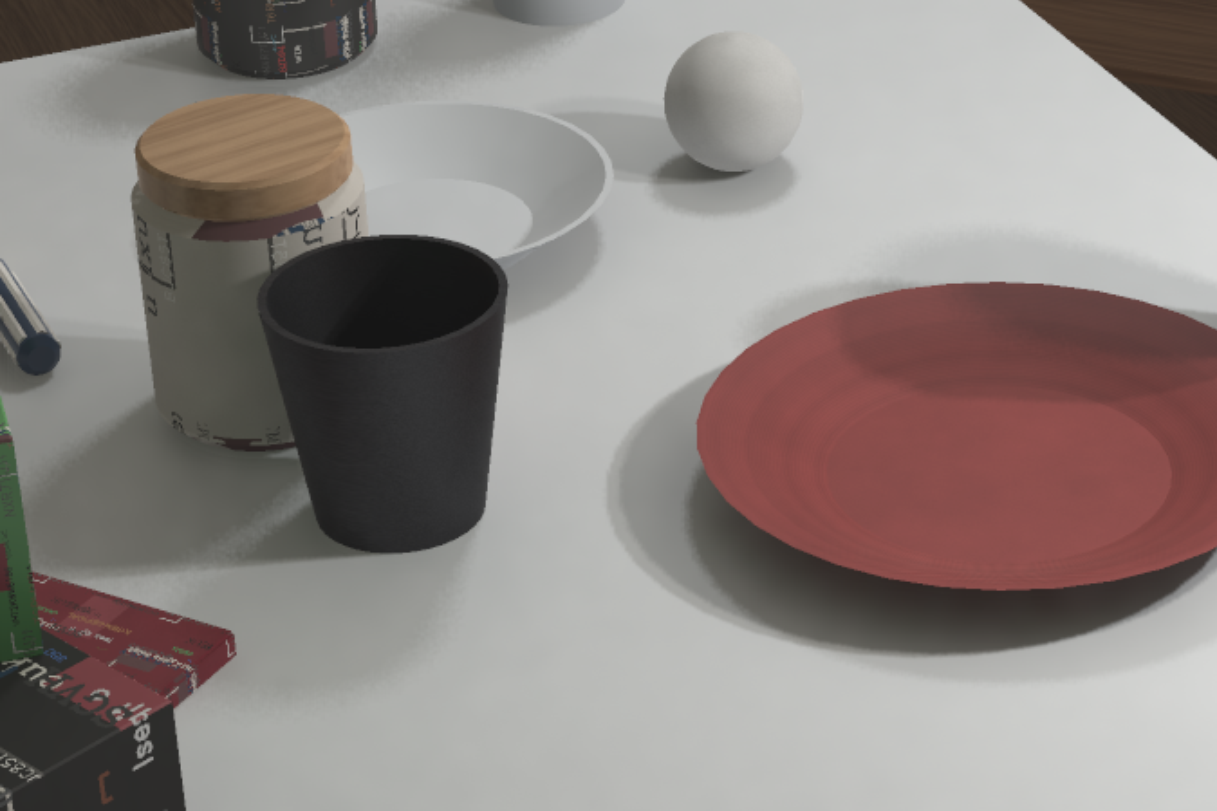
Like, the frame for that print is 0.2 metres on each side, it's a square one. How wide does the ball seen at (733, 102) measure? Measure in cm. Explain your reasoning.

Distance ≈ 144.9 cm
Edges: (665, 101), (802, 101)
Apparent span = 802 - 665 = 137 px
Focal length ≈ 3600 px
Actual span = distance * apparent span / focal length = 144.9 * 137 / 3600 = 5.5 cm
